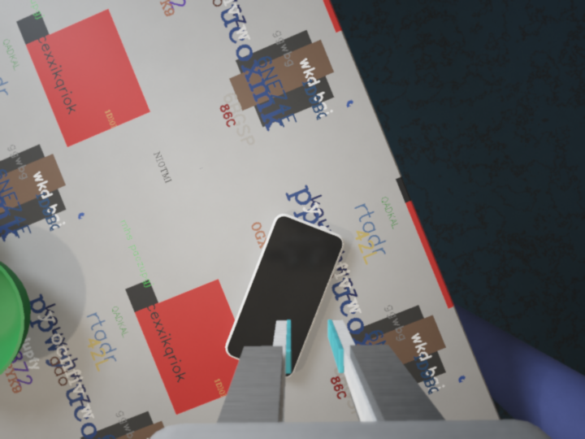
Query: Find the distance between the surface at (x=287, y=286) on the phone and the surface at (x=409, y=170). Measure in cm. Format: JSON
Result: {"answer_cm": 87}
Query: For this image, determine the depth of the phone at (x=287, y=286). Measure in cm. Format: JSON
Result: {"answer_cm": 23.8}
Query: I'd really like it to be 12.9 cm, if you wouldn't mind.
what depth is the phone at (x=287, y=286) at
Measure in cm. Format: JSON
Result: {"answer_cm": 23.8}
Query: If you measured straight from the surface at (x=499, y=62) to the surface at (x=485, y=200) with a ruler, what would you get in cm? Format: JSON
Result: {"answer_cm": 49.8}
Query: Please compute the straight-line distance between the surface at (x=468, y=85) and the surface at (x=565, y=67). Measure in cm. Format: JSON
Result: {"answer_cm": 34.5}
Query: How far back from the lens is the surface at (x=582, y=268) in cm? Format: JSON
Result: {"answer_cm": 94.2}
